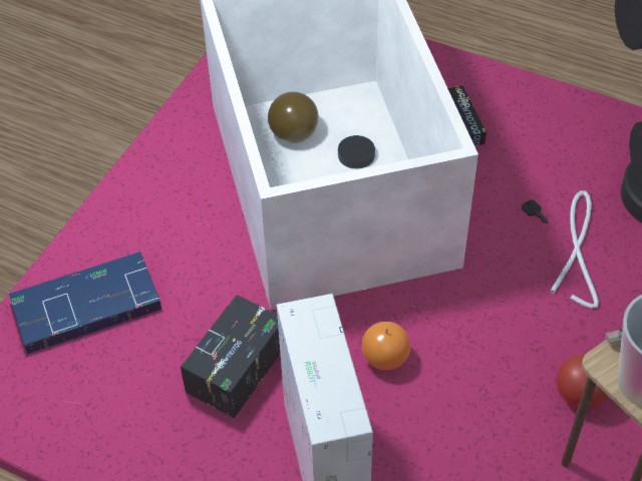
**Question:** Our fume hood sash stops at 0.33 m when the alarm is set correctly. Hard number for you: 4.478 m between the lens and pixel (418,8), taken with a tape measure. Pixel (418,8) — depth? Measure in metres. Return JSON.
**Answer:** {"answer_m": 4.478}

